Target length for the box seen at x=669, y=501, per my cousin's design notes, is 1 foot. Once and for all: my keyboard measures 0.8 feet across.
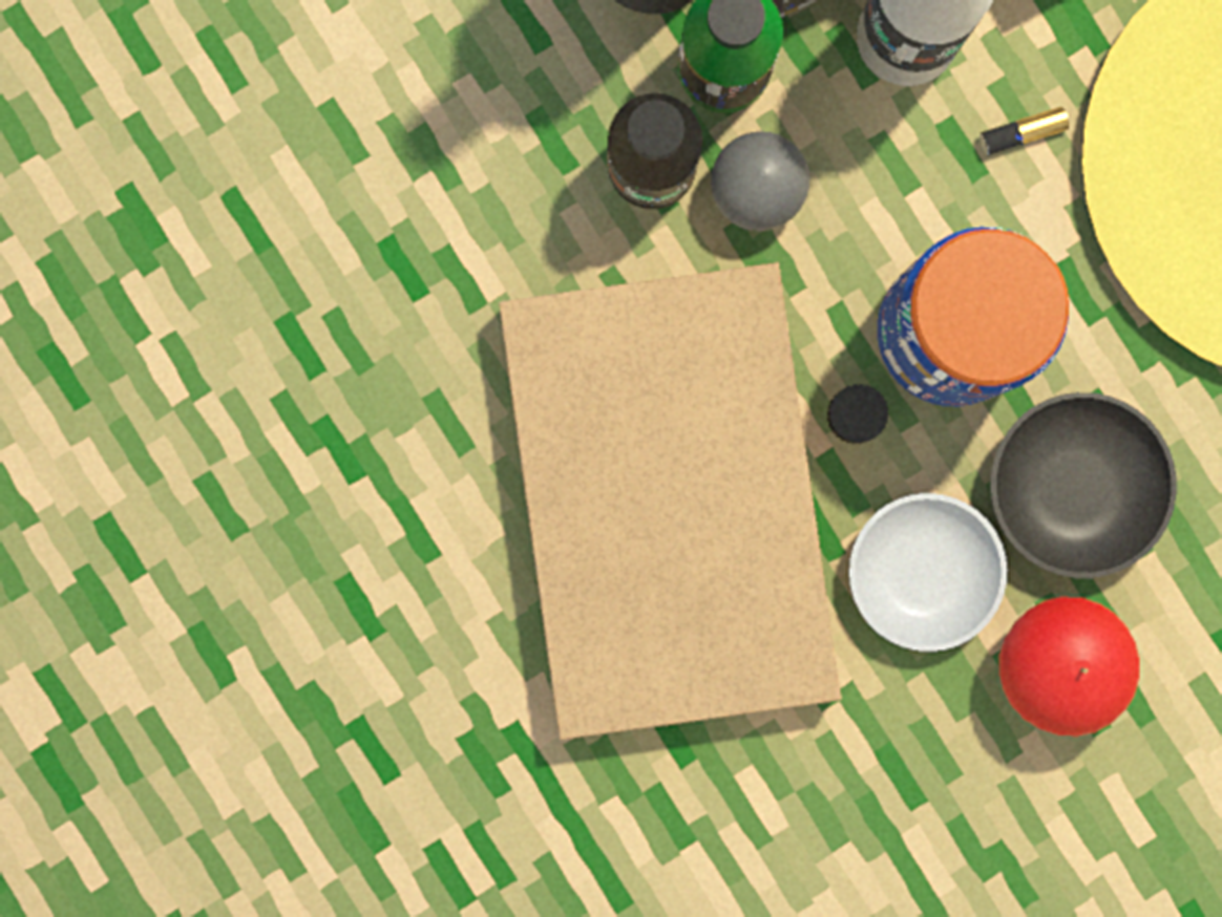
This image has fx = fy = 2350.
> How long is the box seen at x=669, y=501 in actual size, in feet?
About 0.8 feet.
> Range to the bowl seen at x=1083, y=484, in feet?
About 4.5 feet.
